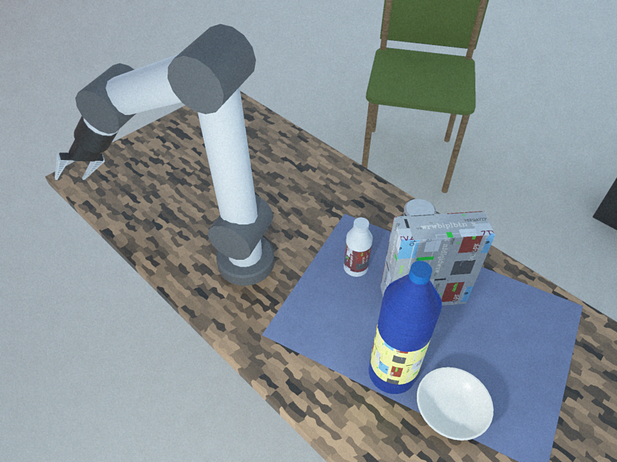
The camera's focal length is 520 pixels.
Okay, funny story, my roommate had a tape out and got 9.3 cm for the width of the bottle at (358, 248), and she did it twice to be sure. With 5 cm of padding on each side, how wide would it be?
19.3 cm
